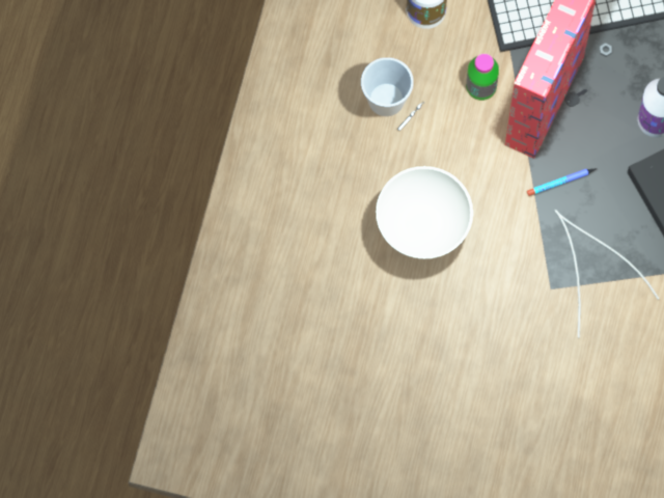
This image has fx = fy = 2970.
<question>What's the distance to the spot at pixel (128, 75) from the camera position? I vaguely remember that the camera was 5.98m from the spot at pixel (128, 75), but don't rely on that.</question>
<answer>Somewhere near 5.75m.</answer>
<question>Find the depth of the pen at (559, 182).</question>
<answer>Around 5m.</answer>
